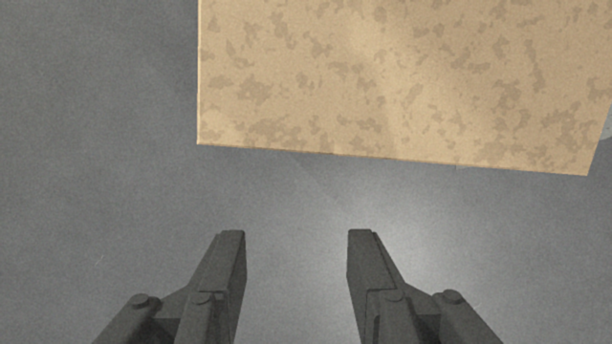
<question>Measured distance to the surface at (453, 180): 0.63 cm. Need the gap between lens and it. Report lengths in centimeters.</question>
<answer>Roughly 22.7 cm. The 0.63 cm figure must have the wrong number or unit.</answer>
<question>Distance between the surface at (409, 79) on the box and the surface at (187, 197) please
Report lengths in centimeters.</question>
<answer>15.5 cm</answer>
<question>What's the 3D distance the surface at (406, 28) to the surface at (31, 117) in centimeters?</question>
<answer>20.1 cm</answer>
